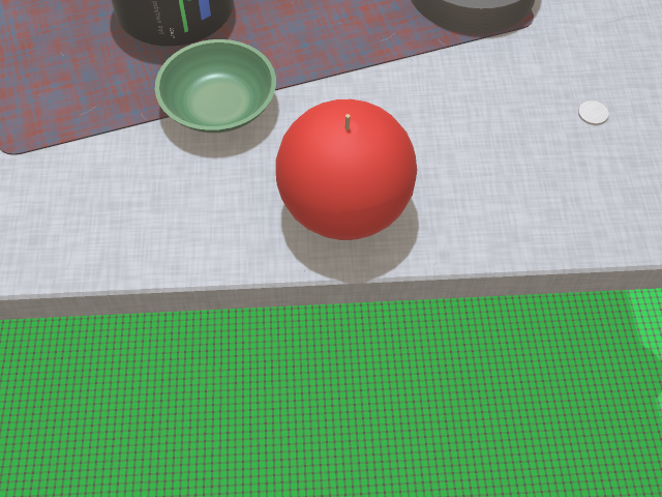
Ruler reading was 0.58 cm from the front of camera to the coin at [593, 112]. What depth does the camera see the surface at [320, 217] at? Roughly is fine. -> approx. 0.48 m
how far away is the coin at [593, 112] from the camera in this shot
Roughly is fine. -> Roughly 0.58 m. The 0.58 cm figure must have the wrong number or unit.
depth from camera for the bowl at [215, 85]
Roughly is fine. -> approx. 0.58 m
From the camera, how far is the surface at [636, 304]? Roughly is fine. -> approx. 1.35 m
